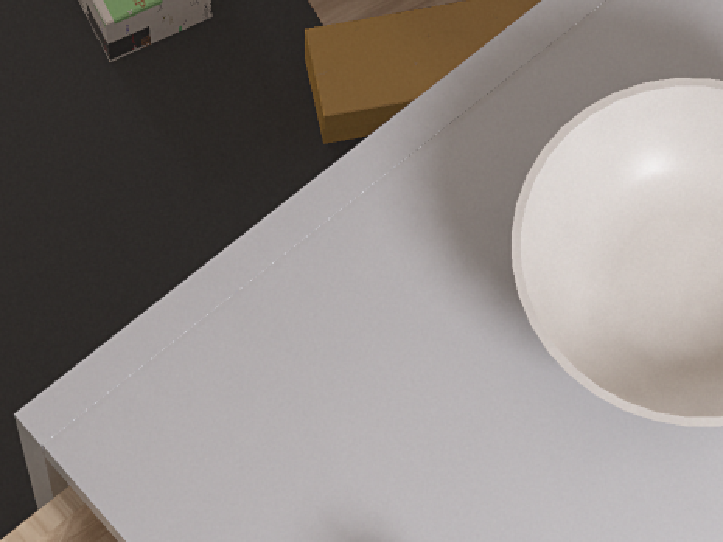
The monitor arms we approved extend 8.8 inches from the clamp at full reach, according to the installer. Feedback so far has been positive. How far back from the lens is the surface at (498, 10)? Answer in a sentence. The surface at (498, 10) sits 57.2 inches from the camera.
